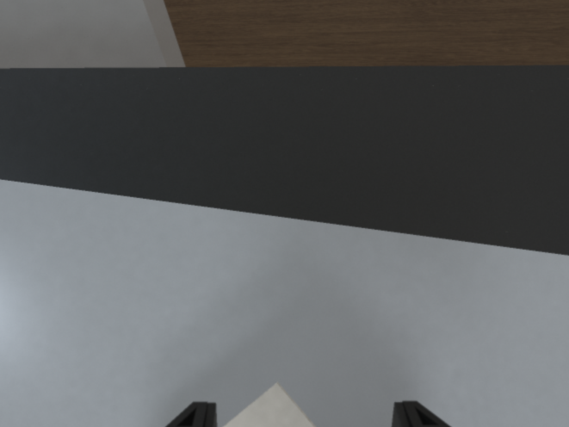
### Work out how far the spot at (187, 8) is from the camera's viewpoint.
Roughly 2.463m.

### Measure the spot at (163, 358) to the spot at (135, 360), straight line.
Roughly 0.017m.

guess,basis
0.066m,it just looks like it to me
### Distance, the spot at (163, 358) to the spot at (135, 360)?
Roughly 0.017m.

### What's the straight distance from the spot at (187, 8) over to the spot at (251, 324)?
Roughly 2.395m.

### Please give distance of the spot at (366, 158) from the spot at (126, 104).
Roughly 0.229m.

